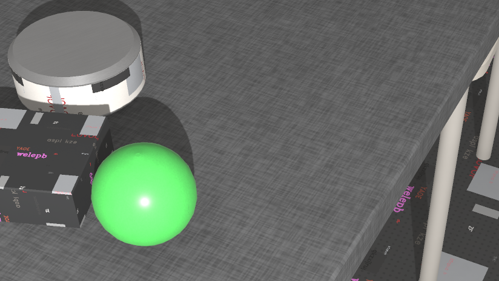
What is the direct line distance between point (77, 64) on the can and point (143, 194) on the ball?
around 14.7cm

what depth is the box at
around 49.3cm

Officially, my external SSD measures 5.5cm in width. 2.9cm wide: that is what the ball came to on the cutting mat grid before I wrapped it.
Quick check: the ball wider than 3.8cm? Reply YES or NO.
NO

